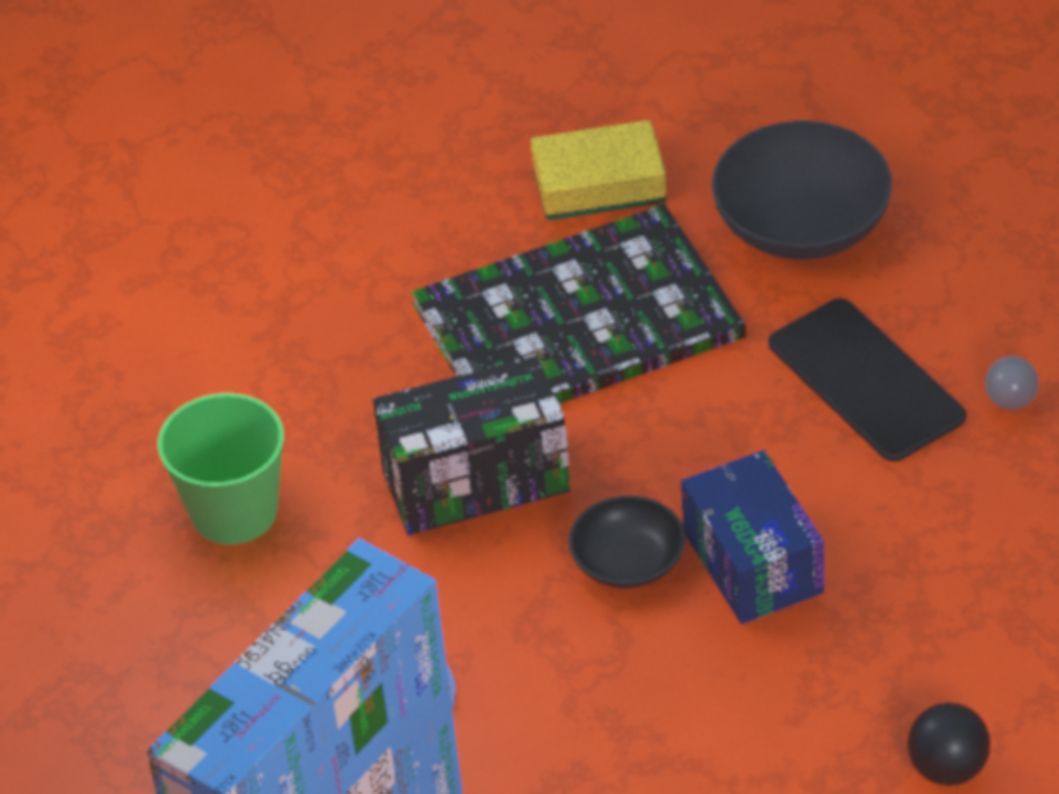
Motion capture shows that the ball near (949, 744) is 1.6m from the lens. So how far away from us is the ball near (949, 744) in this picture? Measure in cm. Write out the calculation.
Distance from the camera: about 160.0 cm (given)
No estimate is needed, so the answer is 160.0 cm.
